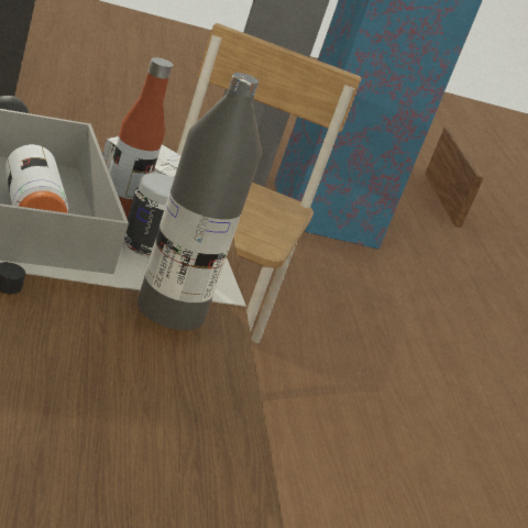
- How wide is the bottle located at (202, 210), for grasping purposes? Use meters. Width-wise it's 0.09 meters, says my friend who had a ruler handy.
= 0.09
